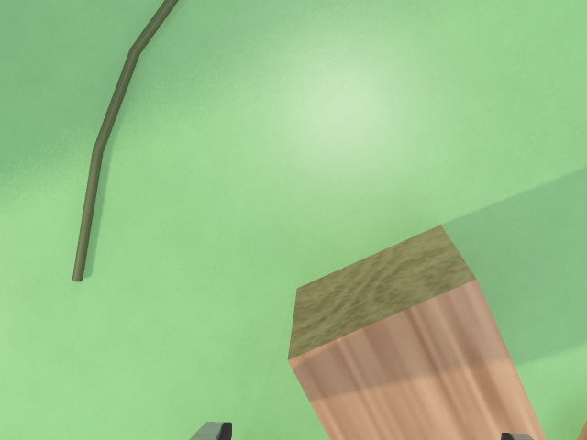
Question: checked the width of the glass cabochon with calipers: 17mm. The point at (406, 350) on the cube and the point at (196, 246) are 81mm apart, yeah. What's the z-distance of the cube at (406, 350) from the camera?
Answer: around 159mm

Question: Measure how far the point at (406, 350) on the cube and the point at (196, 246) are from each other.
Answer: 81mm

